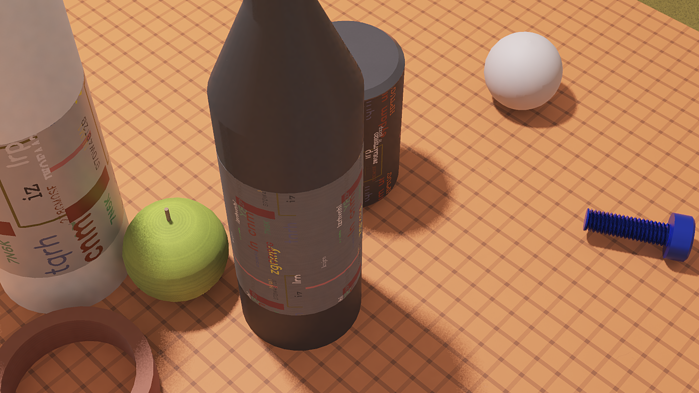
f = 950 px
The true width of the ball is 0.06 m.
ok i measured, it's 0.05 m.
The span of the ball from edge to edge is 0.05 m.
